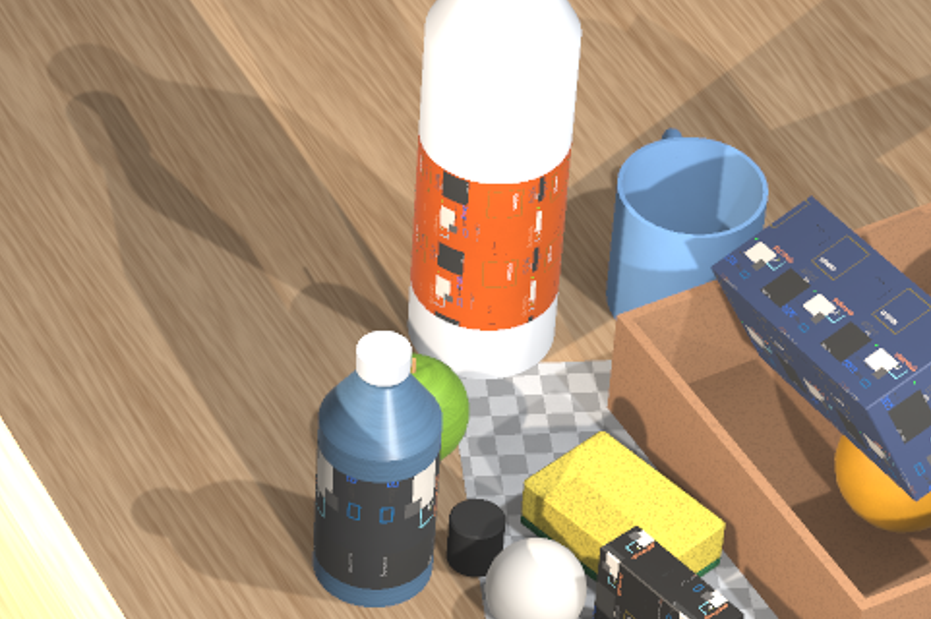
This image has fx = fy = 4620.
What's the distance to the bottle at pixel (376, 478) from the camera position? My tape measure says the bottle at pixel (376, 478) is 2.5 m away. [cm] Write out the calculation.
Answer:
Depth ≈ 250.0 cm, as given
Answer: 250.0 cm
